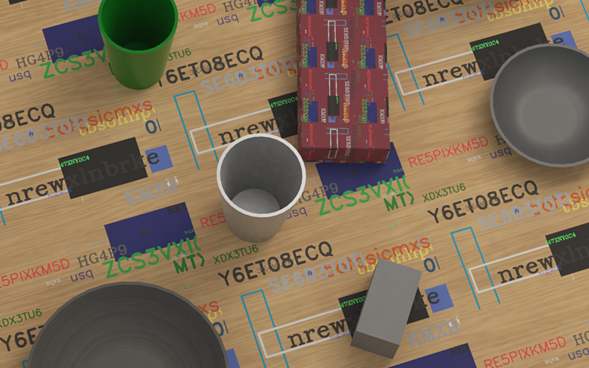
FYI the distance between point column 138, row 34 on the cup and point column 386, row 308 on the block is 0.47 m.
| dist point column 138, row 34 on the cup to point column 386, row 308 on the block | 0.47 m. |
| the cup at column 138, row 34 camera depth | 2.35 m. |
